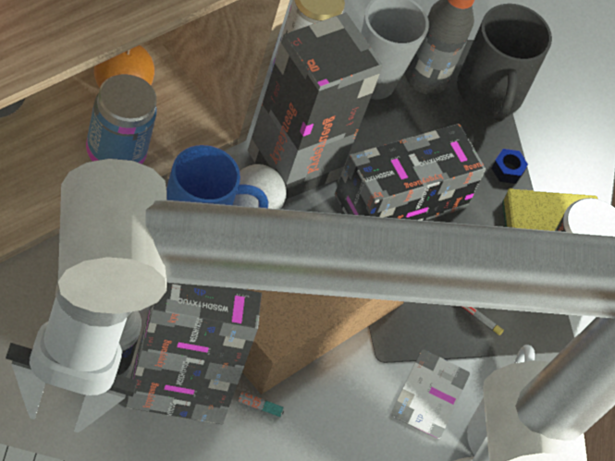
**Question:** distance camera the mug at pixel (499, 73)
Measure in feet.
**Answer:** 7.1 ft

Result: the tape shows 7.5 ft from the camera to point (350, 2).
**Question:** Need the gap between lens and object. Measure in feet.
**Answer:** 7.5 ft

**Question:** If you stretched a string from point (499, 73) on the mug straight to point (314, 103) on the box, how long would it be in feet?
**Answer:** 0.9 ft

